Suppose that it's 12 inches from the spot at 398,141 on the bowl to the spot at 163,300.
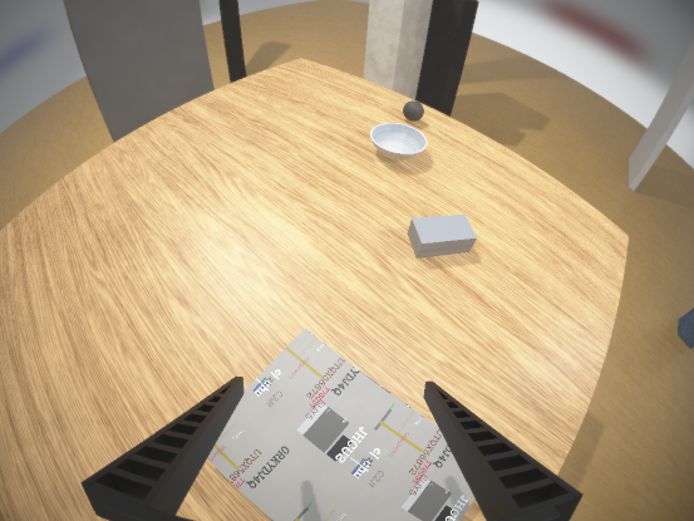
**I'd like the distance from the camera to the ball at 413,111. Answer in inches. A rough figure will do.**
15

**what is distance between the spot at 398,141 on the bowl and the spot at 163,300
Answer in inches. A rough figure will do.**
12

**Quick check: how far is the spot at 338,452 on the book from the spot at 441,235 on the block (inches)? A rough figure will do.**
7

